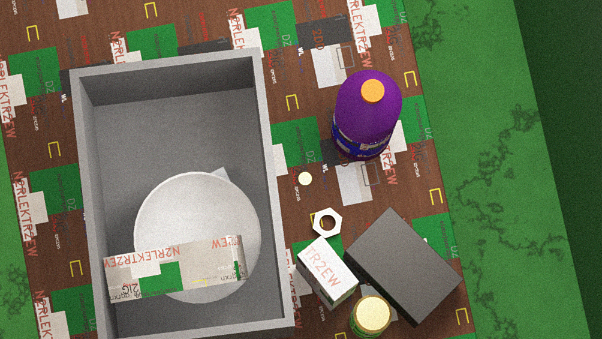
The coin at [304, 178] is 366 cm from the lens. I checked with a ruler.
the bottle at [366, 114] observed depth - 332 cm.
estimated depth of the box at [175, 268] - 337 cm.
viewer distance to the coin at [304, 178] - 366 cm.
